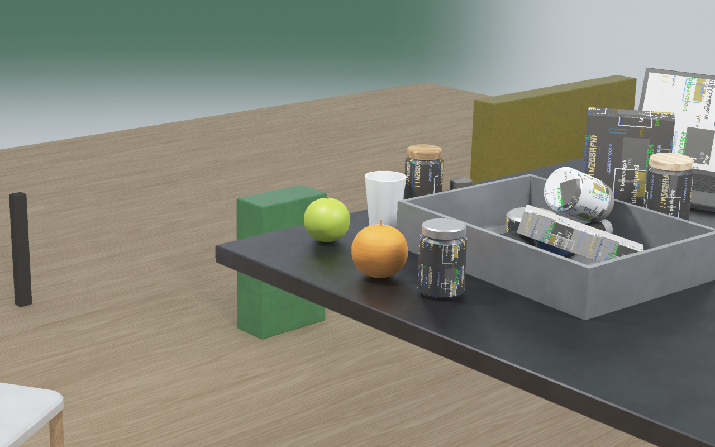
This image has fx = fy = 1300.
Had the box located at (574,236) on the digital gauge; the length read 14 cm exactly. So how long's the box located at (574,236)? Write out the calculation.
Actual size ≈ 14.0 cm (given)
There's nothing to calculate: the length is 14.0 cm.
